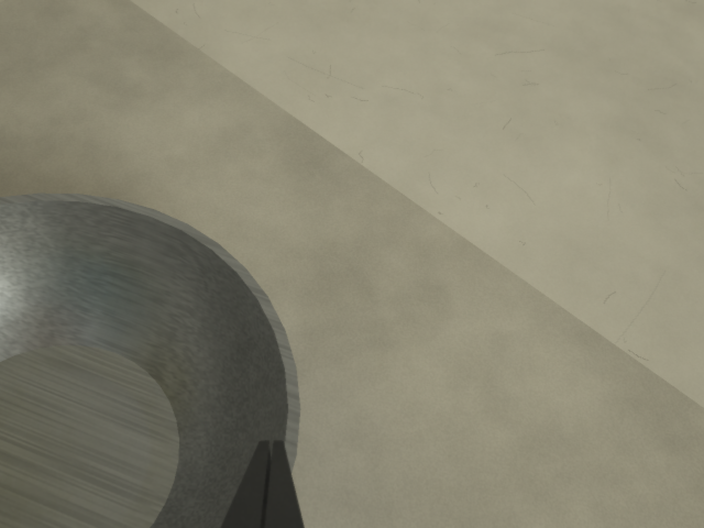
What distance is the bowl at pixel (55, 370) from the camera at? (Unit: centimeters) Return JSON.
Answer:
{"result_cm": 18.3}
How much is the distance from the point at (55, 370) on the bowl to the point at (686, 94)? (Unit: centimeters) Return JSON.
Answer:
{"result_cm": 34.3}
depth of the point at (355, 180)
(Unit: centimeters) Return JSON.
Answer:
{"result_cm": 26.3}
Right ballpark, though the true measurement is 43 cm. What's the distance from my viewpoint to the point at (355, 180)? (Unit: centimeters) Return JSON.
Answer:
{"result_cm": 43}
